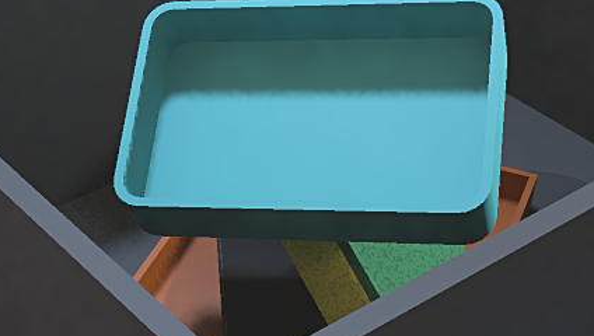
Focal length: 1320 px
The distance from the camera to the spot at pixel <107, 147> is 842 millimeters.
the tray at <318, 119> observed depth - 664 millimeters
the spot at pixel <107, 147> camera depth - 842 millimeters
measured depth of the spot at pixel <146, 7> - 807 millimeters
